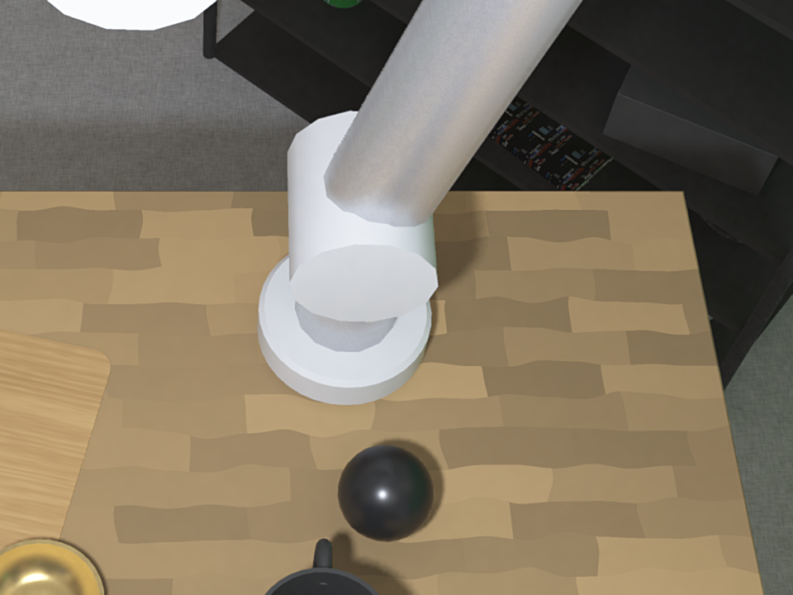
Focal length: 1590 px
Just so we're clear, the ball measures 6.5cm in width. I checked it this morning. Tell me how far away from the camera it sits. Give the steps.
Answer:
True size ~ 6.5 cm (from the question)
Edge pixels: (338, 493), (434, 493)
Apparent size = 434 - 338 = 96 px
Distance from the camera = focal length * true size / apparent size = 1590 * 6.5 / 96 = 107.7 cm
